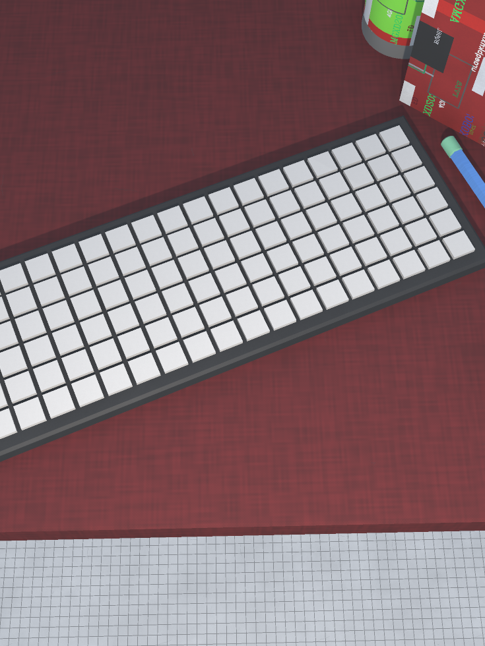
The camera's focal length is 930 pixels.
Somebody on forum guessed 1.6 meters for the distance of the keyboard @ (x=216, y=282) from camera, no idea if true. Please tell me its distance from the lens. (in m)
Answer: 0.619
